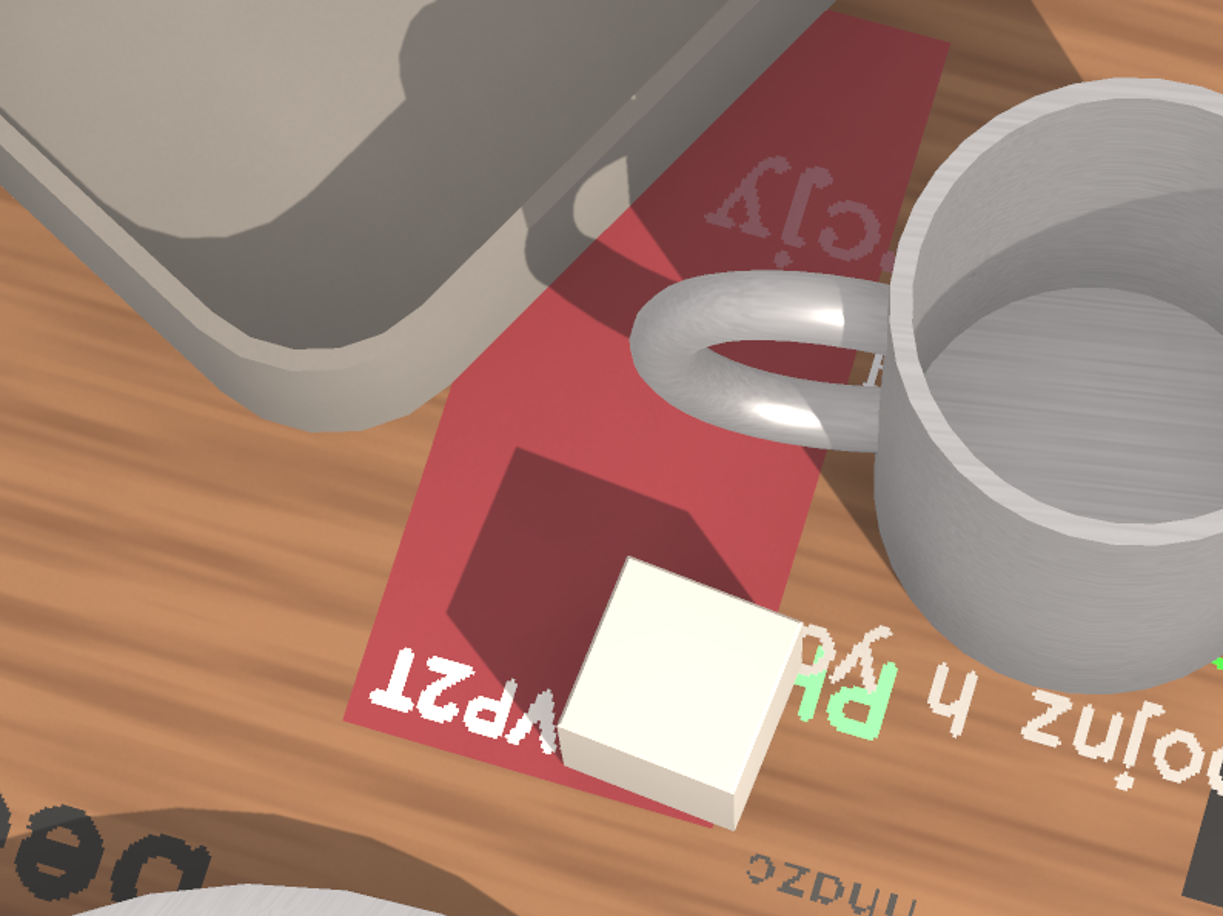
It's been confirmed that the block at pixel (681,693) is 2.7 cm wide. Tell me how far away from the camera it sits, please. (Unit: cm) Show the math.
Physical span ≈ 2.7 cm (as stated)
Endpoints: (587, 655), (774, 730)
Span in pixels = √((774 - 587)² + (730 - 655)²) = 201 px
Focal length ≈ 4640 px
Distance = focal length × physical span / span in pixels = 4640 × 2.7 / 201 = 62.3 cm
